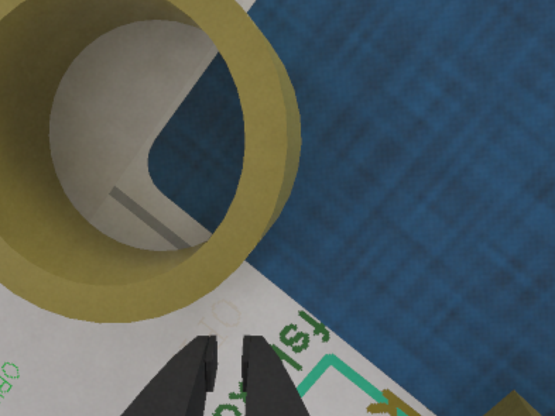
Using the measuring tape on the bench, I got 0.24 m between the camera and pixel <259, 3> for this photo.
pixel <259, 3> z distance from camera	0.24 m
